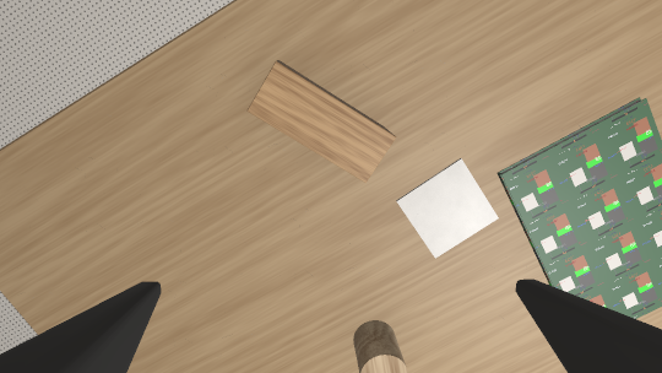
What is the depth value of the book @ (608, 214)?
510 millimeters
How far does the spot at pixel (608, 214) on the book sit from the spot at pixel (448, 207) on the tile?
165 millimeters
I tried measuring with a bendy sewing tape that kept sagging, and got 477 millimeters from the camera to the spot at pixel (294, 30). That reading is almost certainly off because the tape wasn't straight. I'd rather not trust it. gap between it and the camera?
451 millimeters
